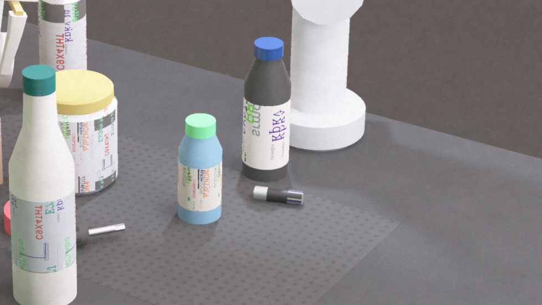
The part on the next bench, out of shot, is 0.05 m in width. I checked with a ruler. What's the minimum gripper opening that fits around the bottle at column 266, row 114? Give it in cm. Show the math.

Depth: about 193.4 cm
Edge pixels: (243, 108), (290, 110)
Apparent size = sqrt((290 - 243)^2 + (110 - 108)^2) = 47 px
Focal length: about 1880 px
Actual size = depth * apparent size / focal length = 193.4 * 47 / 1880 = 4.8 cm
